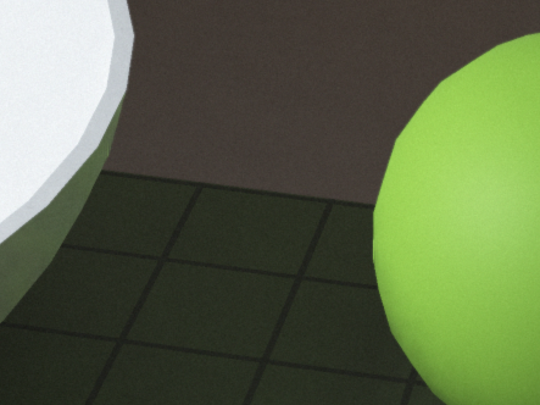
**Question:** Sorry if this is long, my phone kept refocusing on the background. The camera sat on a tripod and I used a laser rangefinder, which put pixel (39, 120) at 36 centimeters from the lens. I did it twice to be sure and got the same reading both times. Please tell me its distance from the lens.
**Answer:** The depth is 36 centimeters.

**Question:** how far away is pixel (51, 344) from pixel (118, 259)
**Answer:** I get 2.5 centimeters.

